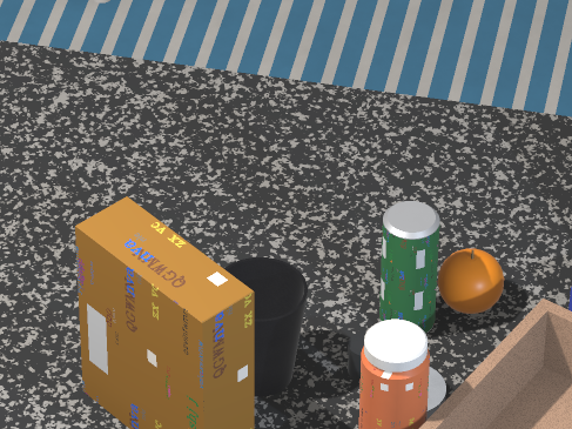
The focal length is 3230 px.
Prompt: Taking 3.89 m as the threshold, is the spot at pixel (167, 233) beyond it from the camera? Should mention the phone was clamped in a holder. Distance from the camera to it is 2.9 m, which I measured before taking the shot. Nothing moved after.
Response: No

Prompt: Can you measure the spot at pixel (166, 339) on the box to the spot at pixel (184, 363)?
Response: 0.03 m

